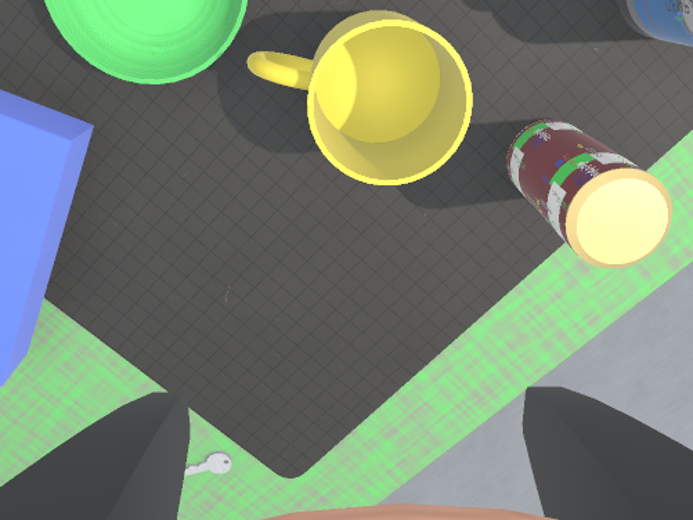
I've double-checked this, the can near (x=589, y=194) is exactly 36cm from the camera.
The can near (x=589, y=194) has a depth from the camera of 36cm.
